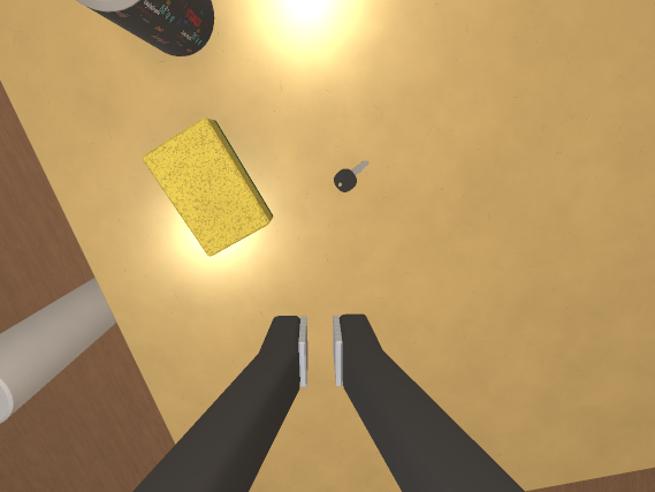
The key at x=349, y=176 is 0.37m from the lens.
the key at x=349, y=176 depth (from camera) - 0.37m
